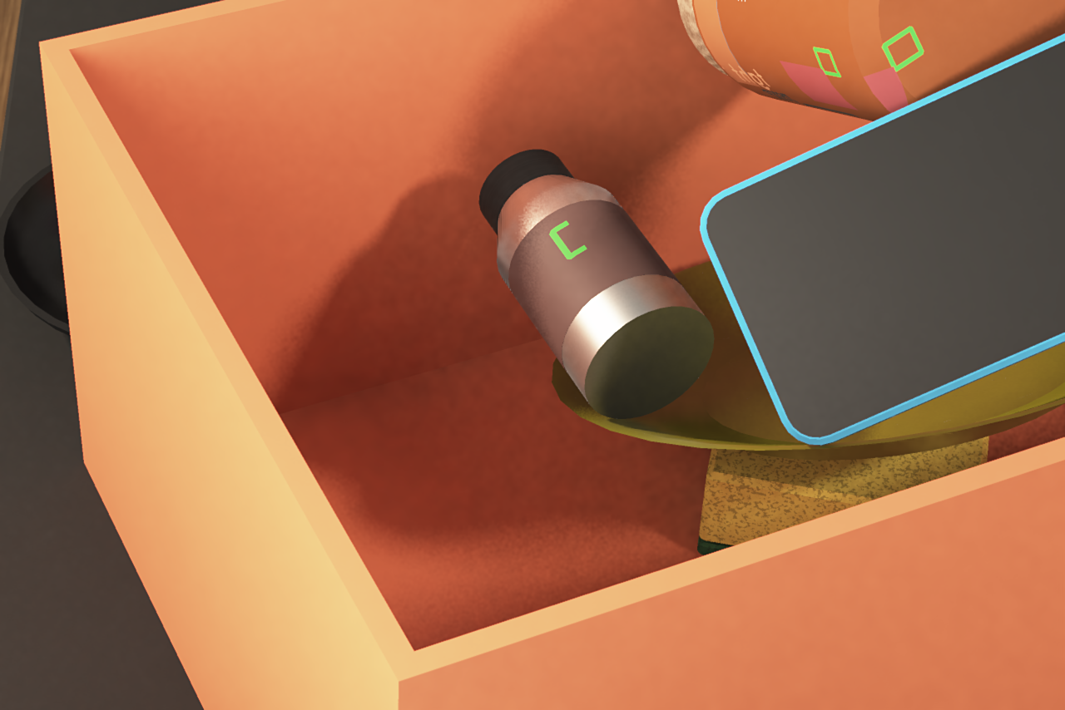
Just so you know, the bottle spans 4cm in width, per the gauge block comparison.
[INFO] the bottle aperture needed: 4cm
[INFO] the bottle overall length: 9cm
